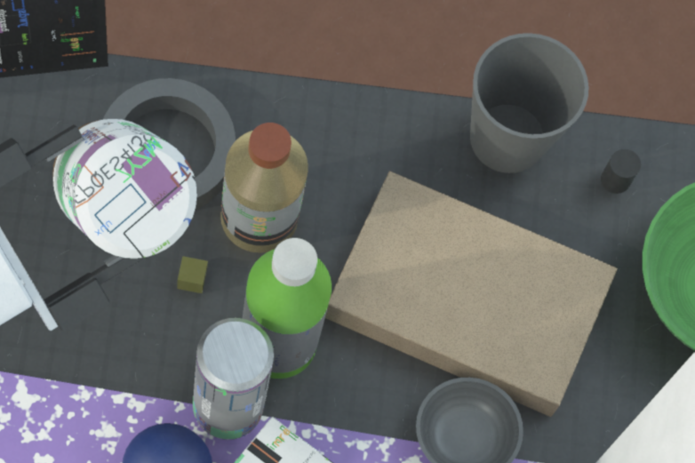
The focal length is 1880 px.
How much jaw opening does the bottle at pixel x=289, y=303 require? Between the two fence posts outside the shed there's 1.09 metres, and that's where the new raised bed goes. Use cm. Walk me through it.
Distance from the camera ≈ 131.1 cm
Edges: (245, 298), (323, 317)
Apparent span = √((323 − 245)² + (317 − 298)²) = 80 px
Physical span = distance from the camera × apparent span / focal length = 131.1 × 80 / 1880 = 5.6 cm
